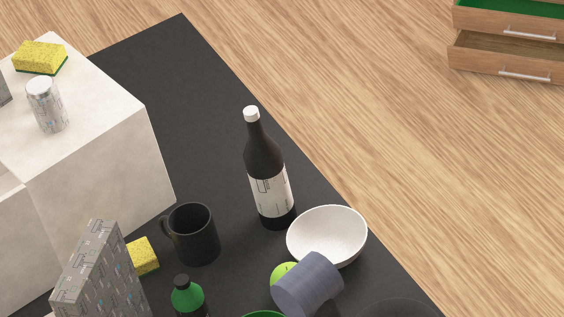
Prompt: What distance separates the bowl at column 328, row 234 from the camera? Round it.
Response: 2.7 m.

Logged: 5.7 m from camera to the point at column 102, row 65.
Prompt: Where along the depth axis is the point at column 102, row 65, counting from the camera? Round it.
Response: 5.7 m.

